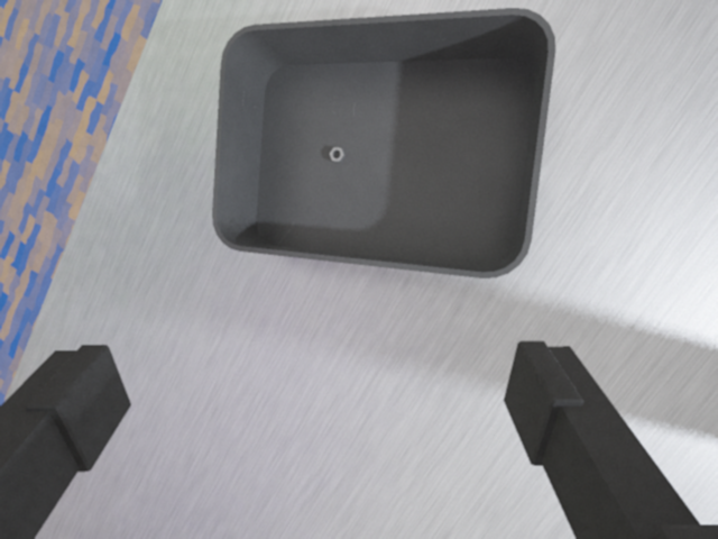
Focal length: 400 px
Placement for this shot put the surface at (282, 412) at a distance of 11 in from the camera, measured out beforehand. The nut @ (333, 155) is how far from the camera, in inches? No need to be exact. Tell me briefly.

The nut @ (333, 155) has a depth from the camera of 10 in.

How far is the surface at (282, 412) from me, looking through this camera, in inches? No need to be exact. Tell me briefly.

Along the camera's viewing axis, the surface at (282, 412) is 11 in out.

